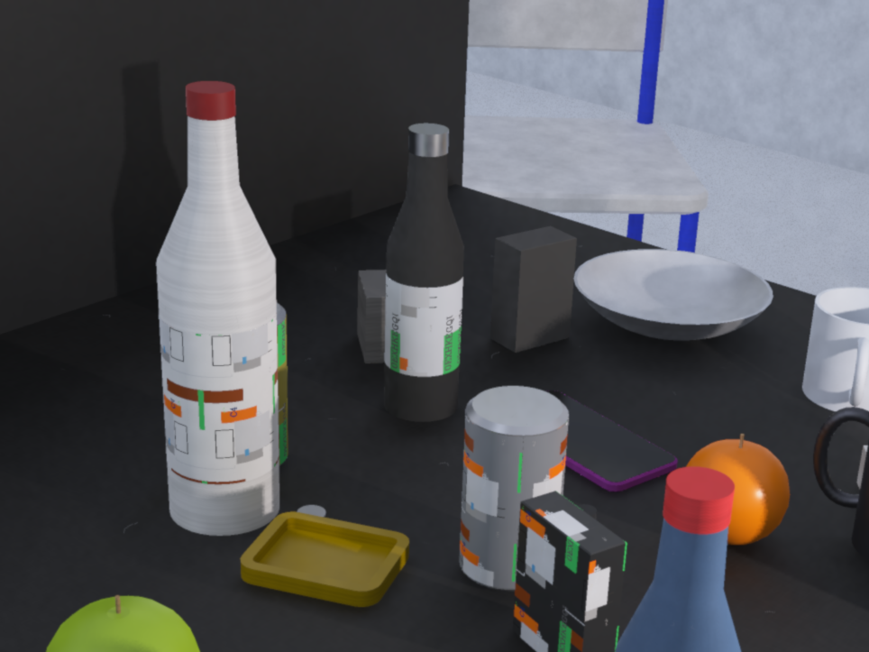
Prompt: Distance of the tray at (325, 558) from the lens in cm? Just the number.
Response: 100.7

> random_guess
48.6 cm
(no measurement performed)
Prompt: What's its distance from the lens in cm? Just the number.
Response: 100.7

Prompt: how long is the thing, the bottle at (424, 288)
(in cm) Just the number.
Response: 23.6

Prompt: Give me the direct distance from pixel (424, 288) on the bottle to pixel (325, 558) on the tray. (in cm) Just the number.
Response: 24.5

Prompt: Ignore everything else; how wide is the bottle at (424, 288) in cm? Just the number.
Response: 5.9

